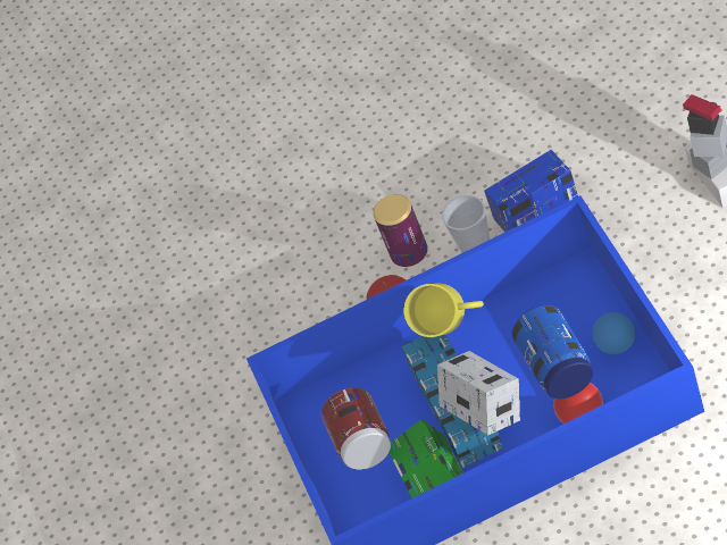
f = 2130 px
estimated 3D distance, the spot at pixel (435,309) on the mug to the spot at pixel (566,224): 0.3 meters.
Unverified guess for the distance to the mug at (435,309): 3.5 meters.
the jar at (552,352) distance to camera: 3.2 meters.
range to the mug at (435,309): 3.4 meters.
